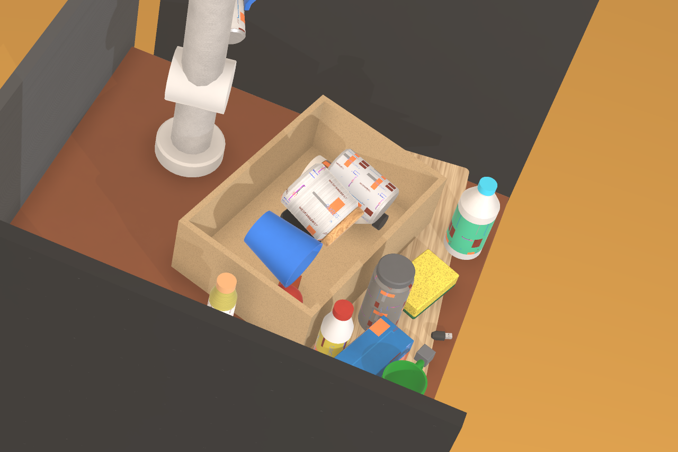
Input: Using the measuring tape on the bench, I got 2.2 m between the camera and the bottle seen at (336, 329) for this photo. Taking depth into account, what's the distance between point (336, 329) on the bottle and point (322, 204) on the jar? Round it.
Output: 0.2 m.
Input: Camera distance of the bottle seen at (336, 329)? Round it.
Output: 2.2 m.
